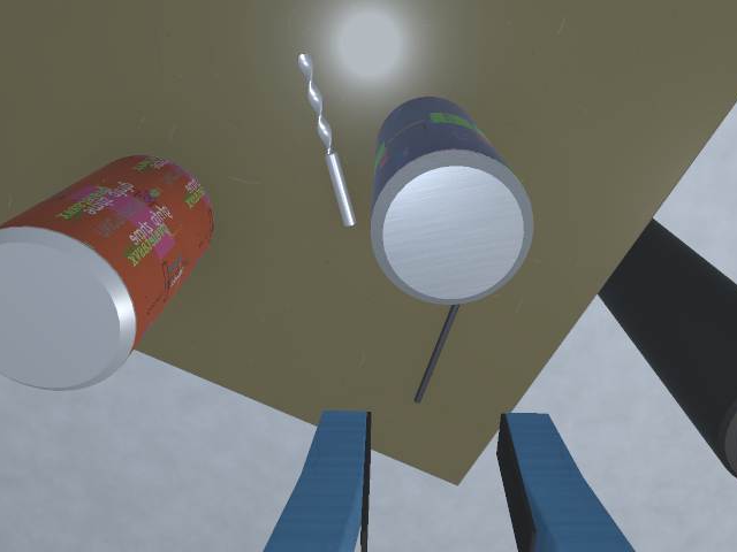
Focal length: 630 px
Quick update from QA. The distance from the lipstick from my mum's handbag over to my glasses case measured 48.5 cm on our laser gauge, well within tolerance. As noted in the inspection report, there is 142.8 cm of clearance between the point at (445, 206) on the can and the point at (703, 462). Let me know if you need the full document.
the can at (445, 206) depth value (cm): 21.8
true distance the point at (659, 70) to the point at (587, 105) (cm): 4.1
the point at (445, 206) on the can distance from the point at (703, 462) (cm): 142.8
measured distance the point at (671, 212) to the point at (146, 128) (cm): 104.7
